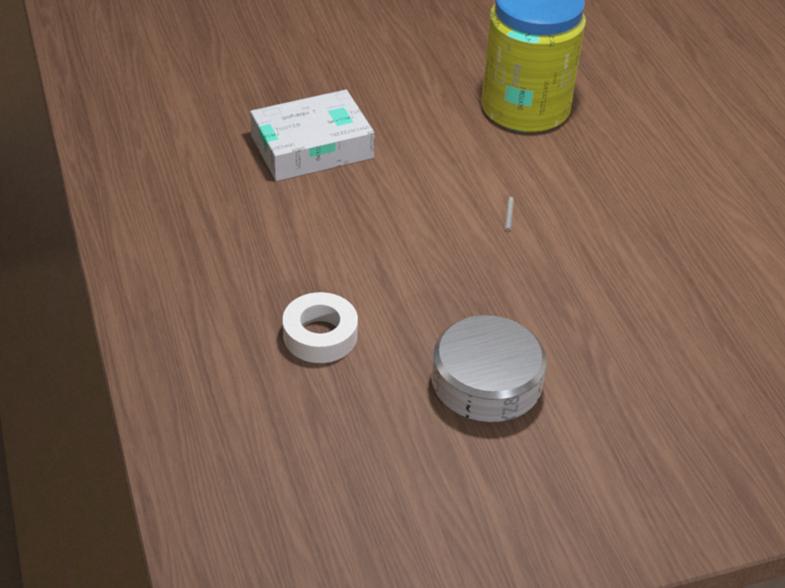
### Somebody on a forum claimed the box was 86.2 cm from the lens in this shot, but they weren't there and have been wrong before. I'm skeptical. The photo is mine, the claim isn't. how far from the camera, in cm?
around 114.3 cm

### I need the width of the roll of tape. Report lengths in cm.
around 5.8 cm

